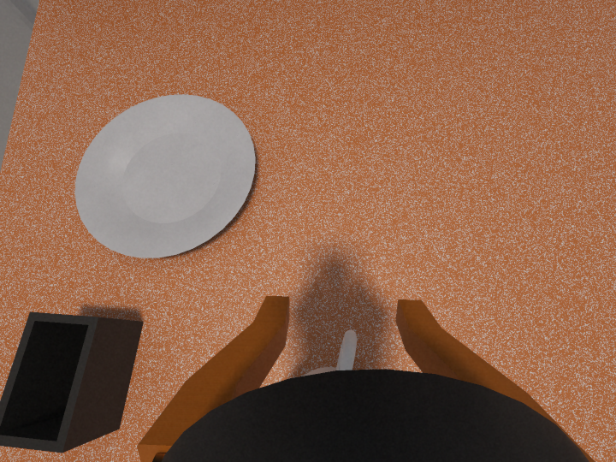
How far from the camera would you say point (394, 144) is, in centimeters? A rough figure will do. ~41 cm
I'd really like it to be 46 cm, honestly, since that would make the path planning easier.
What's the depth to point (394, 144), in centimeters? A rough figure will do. ~41 cm
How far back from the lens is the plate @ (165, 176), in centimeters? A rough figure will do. ~41 cm
